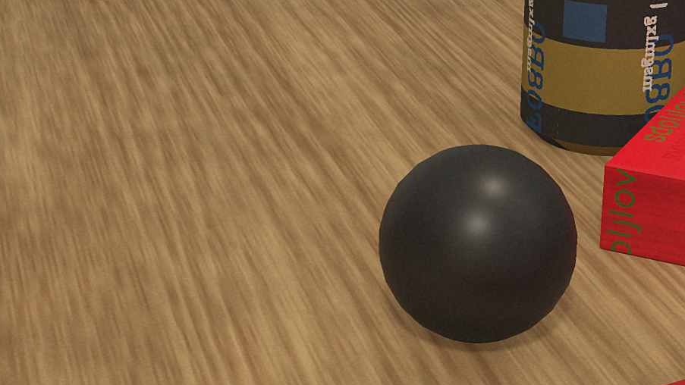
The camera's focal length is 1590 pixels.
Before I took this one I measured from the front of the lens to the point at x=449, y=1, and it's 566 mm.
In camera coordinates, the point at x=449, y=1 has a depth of 566 mm.
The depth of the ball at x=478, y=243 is 312 mm.
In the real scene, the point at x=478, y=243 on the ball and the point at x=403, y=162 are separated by 118 mm, point to point.
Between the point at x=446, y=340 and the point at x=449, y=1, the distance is 250 mm.
